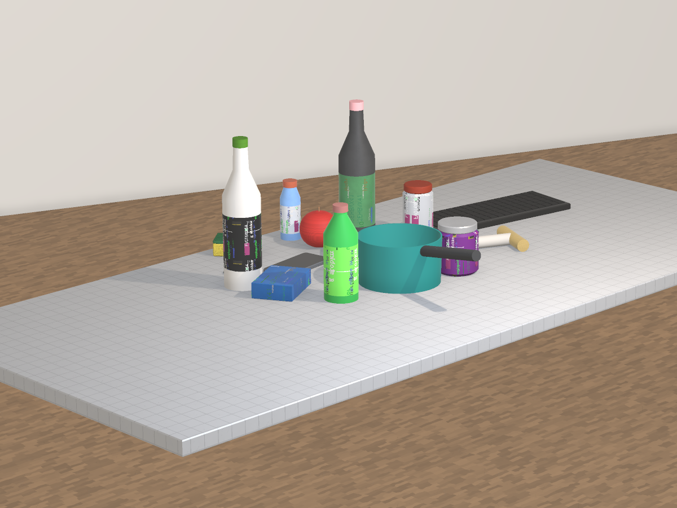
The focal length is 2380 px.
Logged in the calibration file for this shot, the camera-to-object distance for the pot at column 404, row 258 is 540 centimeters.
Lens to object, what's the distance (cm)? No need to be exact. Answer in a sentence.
The camera is 540 centimeters from the pot at column 404, row 258.
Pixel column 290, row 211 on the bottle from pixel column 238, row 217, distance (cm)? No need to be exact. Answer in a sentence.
I get 42 centimeters.
